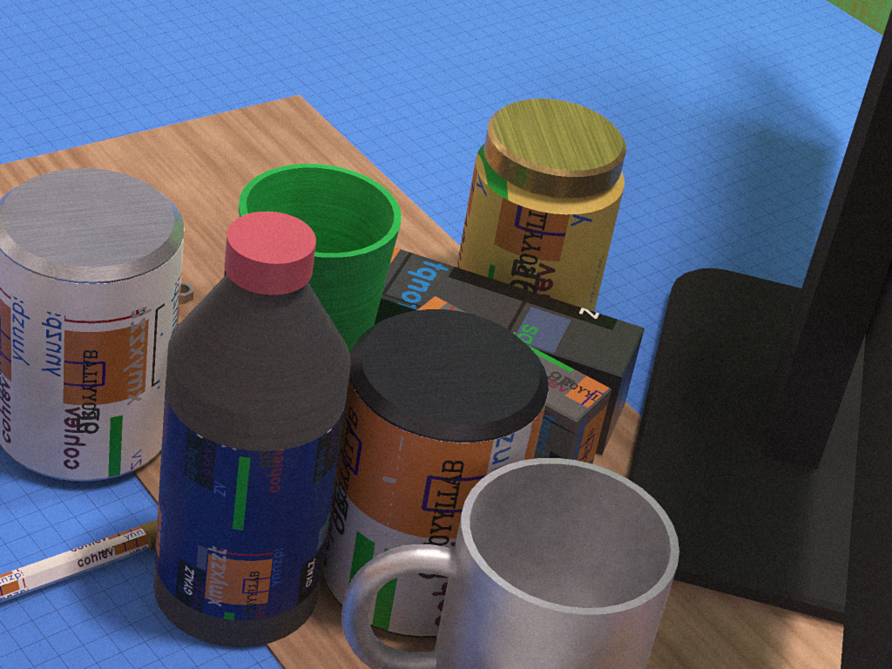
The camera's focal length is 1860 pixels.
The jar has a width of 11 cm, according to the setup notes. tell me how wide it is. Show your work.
True size = 11.0 cm, as given
There's nothing to calculate: the width is 11.0 cm.
